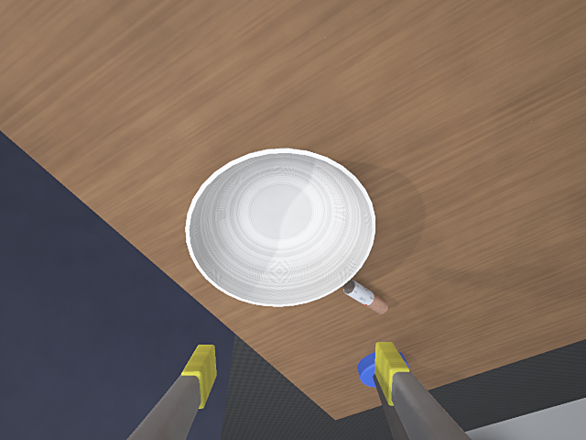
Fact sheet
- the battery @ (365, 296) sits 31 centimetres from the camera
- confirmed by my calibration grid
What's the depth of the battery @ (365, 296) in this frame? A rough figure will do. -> According to the information above, 31 centimetres.
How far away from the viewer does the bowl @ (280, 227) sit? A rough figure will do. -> 26 centimetres from the camera.
